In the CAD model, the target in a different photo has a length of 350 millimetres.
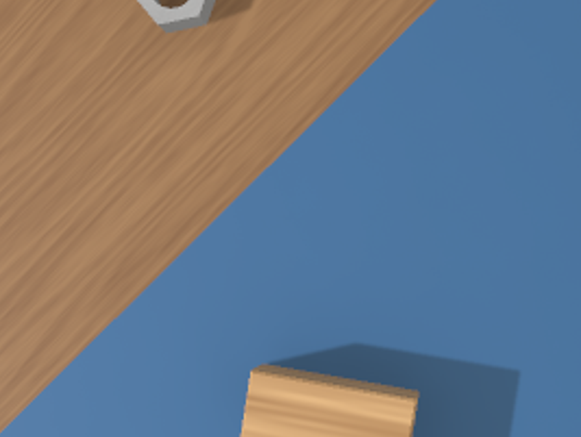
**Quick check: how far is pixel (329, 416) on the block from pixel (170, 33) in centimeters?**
14.9

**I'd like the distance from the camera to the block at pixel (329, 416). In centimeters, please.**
35

